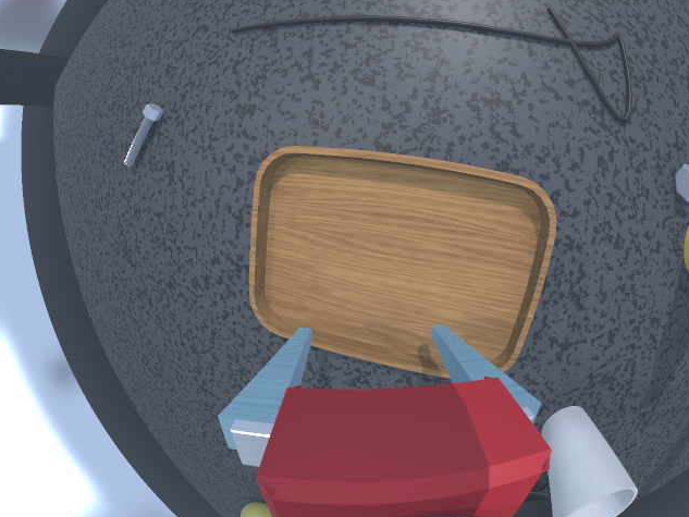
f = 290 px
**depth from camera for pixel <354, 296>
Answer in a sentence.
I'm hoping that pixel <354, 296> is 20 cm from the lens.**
The distance between the lens and pixel <354, 296> is 20.3 cm.

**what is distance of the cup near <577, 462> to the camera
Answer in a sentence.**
The cup near <577, 462> sits 11.5 cm from the camera.

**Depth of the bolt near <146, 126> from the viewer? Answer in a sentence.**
Along the camera's viewing axis, the bolt near <146, 126> is 22.3 cm out.

